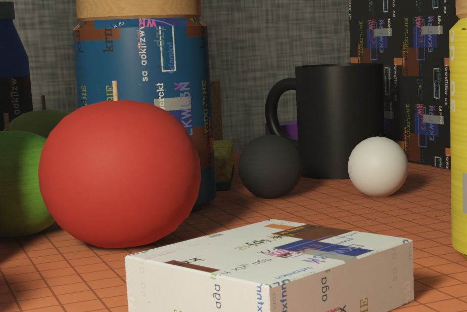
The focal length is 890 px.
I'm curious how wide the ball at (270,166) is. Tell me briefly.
Around 4.2 centimetres, I'd say.
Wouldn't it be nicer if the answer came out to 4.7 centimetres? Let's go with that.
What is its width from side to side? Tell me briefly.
Around 4.2 centimetres across.
